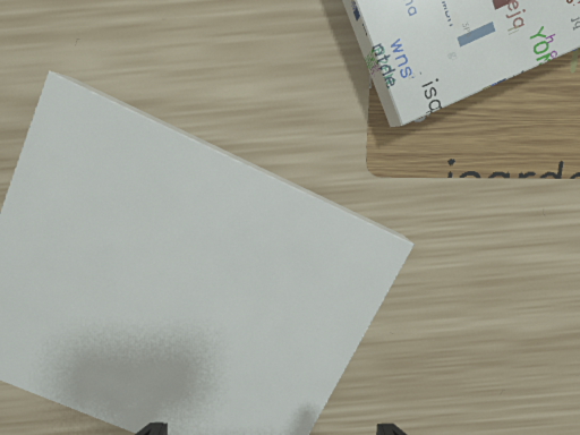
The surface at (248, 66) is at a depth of 8 inches.
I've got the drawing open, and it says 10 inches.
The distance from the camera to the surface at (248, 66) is 10 inches.
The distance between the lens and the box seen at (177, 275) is 10 inches.
